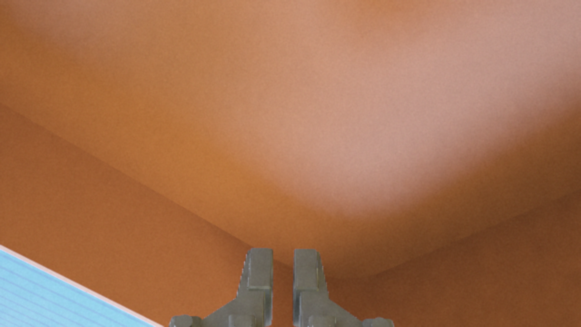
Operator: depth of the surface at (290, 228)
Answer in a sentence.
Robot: That's 26.2 cm.
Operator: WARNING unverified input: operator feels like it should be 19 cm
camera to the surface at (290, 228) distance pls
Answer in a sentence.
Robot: I'd estimate 26.2 cm.
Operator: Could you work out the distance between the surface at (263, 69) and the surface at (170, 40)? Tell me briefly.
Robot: Around 3.7 cm.
